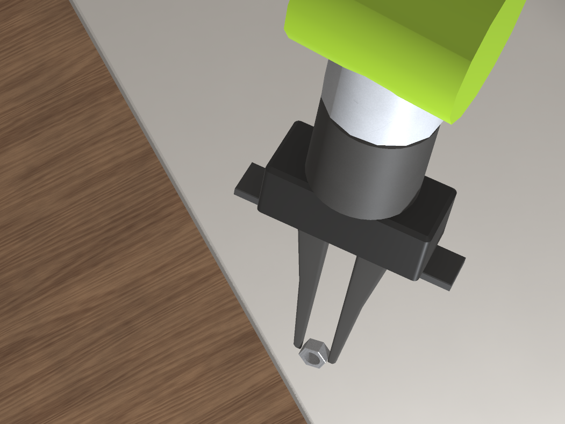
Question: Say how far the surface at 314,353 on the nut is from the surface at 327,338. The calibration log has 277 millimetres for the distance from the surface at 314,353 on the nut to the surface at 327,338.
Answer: 277 millimetres

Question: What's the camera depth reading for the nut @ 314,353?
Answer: 935 millimetres

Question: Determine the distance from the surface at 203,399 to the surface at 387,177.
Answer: 931 millimetres

